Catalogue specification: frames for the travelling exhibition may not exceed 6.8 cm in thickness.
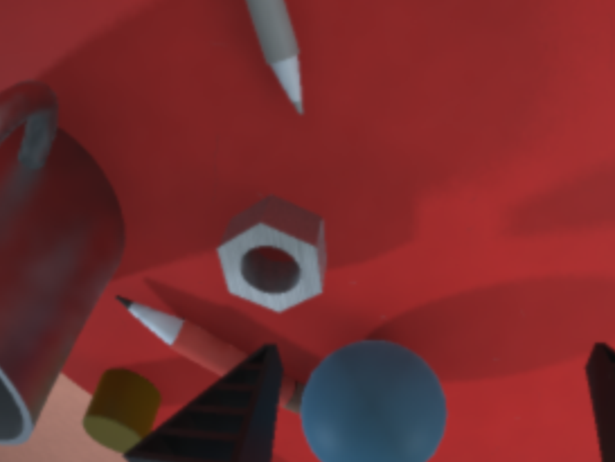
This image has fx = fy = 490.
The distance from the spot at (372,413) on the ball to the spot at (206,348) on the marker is 7.8 cm.
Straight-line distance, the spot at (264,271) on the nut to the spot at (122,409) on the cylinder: 11.1 cm.
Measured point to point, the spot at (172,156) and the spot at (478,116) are 9.7 cm apart.
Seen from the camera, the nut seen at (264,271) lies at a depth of 17.1 cm.
